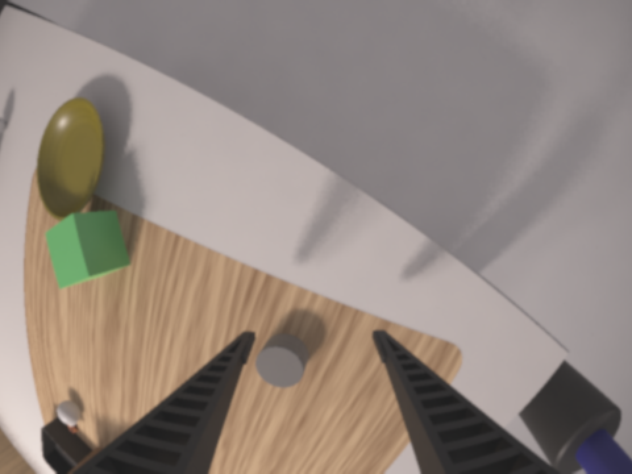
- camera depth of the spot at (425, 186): 764 millimetres.
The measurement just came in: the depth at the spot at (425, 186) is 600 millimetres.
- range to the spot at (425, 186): 600 millimetres.
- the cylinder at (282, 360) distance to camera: 137 millimetres.
